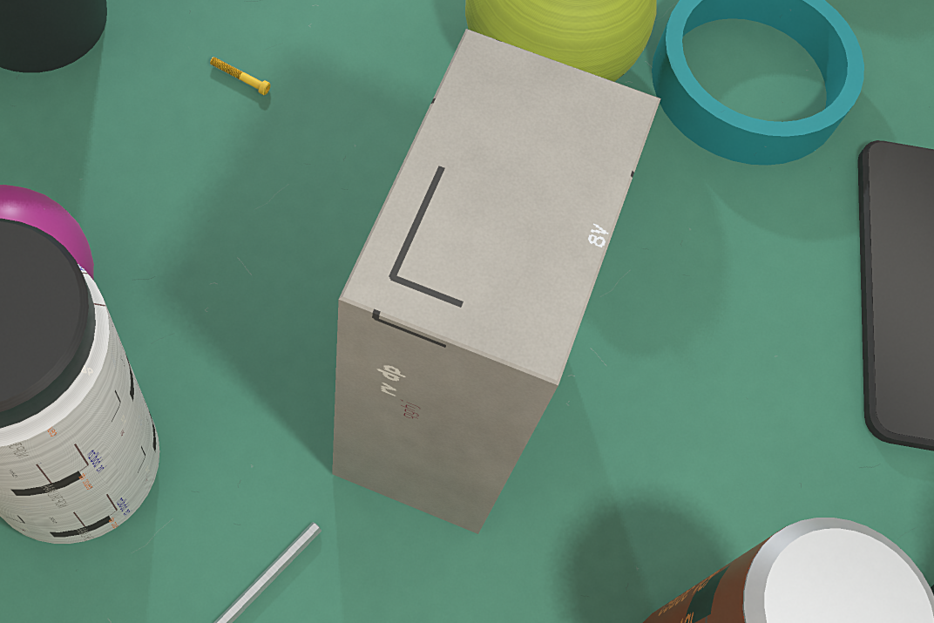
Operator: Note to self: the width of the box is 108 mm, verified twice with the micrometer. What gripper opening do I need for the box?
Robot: 108 mm
